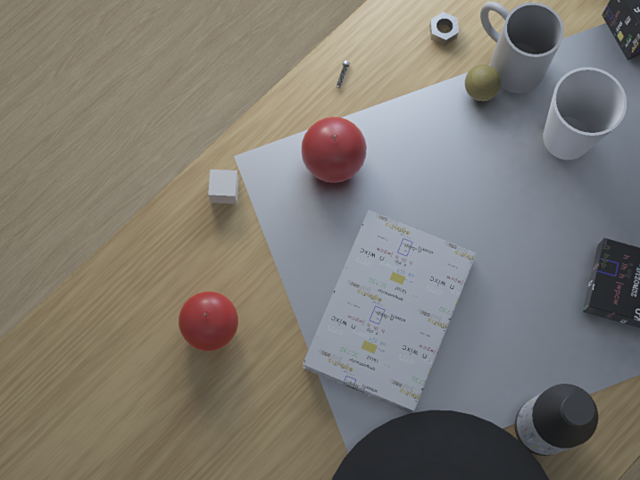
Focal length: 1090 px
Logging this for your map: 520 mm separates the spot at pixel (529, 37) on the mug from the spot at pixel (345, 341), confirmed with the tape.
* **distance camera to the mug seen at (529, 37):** 1575 mm
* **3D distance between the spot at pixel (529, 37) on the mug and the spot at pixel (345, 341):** 520 mm
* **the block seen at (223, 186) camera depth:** 1502 mm
